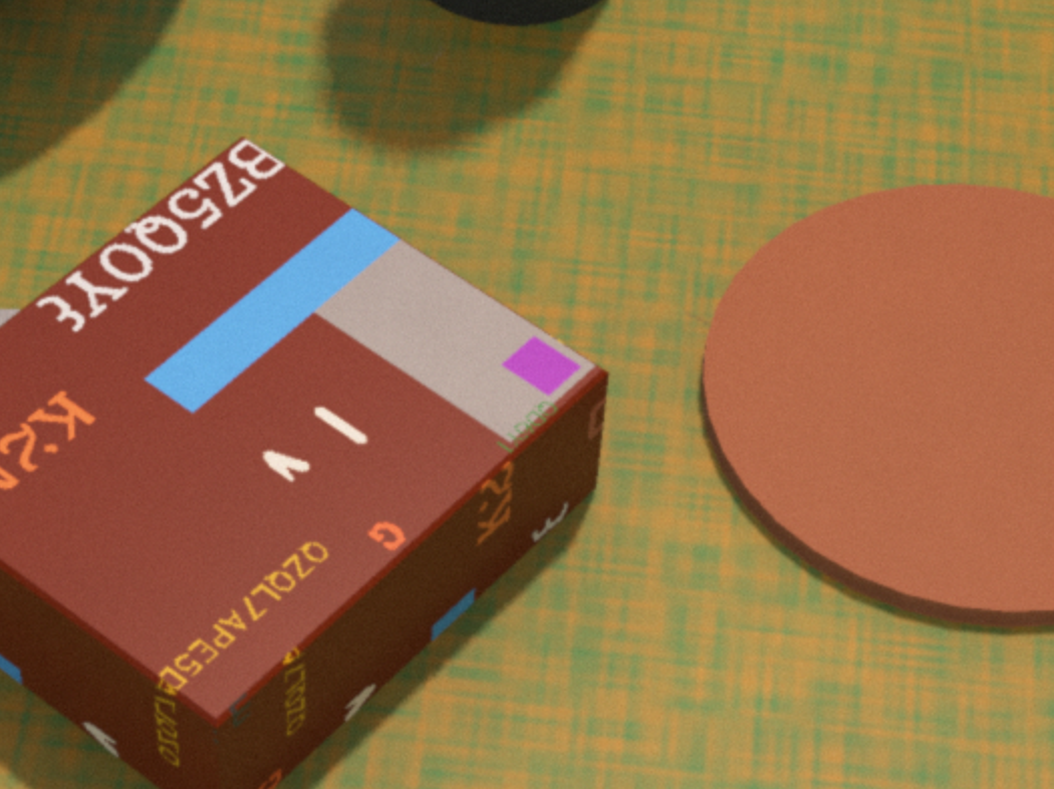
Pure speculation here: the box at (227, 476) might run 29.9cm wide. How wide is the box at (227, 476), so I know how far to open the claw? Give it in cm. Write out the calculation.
Depth ≈ 46.7 cm
Edge pixels: (4, 669), (440, 263)
Size in the image = √((440 - 4)² + (669 - 263)²) = 596 px
Focal length ≈ 3100 px
Actual size = depth · size in the image / focal length = 46.7 · 596 / 3100 = 9.0 cm
